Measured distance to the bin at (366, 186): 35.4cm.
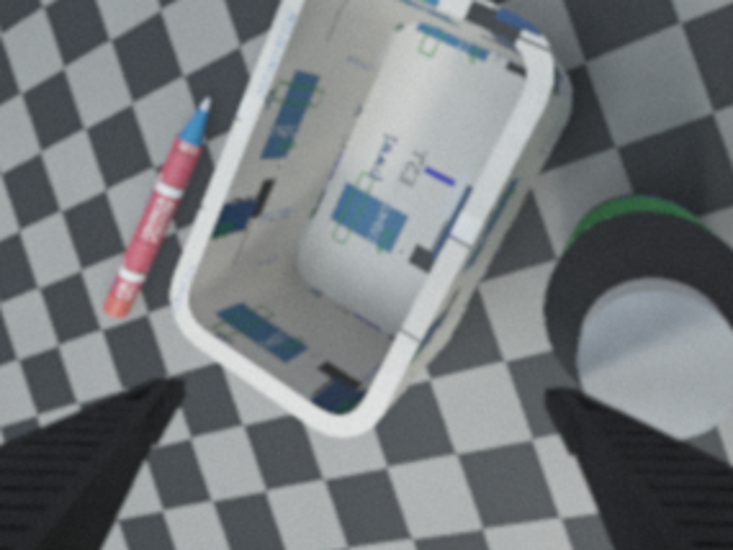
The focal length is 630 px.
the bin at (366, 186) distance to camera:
35.4cm
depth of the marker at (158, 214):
39.6cm
